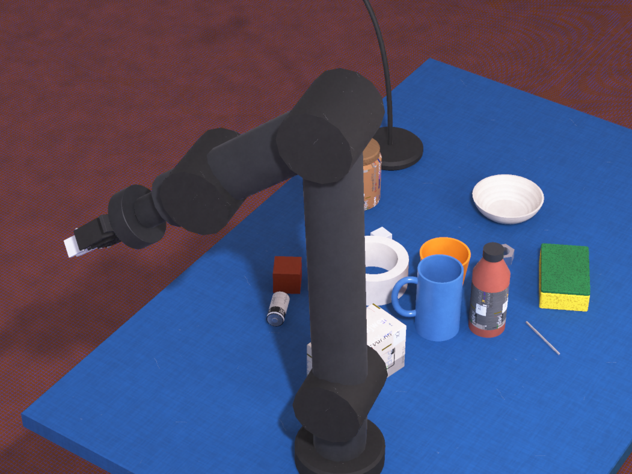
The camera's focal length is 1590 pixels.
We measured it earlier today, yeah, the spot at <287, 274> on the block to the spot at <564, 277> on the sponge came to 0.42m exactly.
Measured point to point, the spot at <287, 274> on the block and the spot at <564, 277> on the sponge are 0.42m apart.
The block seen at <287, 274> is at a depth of 2.41m.
